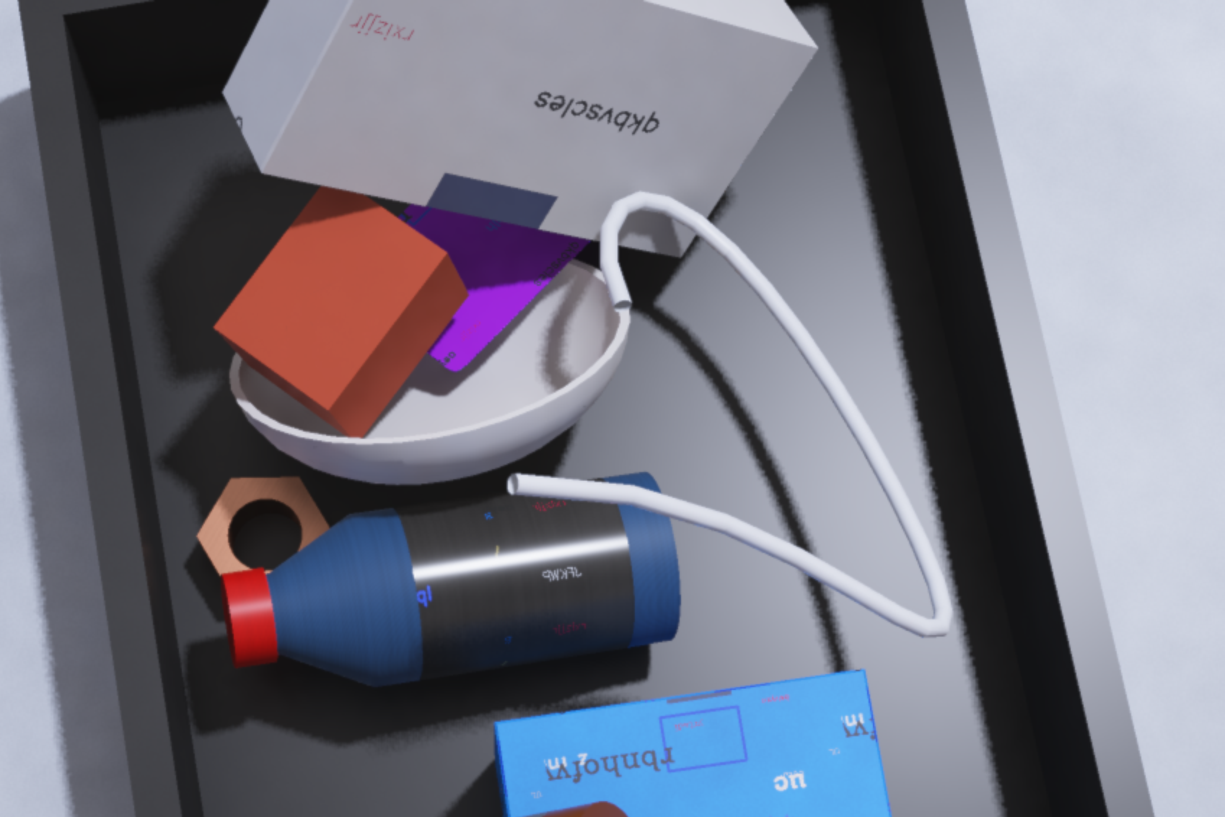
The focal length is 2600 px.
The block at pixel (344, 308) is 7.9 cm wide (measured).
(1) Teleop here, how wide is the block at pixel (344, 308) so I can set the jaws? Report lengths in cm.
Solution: According to the information above, 7.9 cm.
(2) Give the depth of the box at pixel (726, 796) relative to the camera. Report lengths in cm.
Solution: 102.6 cm.
